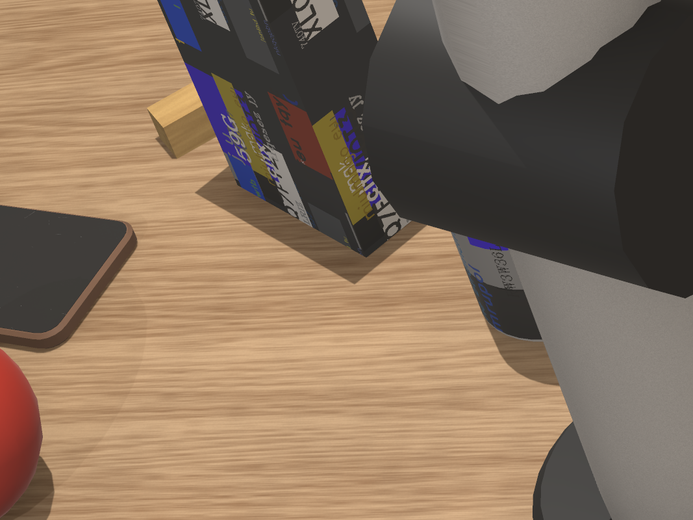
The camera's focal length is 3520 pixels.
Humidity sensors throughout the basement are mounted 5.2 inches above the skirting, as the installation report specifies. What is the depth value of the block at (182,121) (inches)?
57.1
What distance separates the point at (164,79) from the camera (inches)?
59.2
